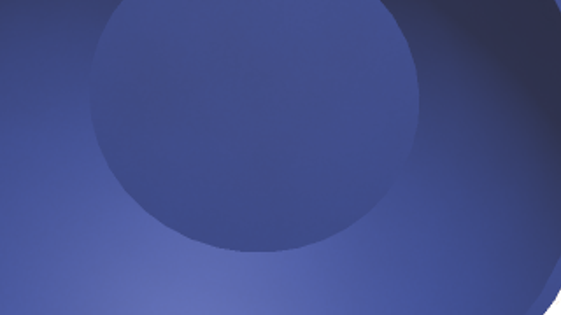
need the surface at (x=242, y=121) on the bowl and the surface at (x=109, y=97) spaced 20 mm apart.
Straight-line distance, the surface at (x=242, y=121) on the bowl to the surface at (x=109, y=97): 27 mm.
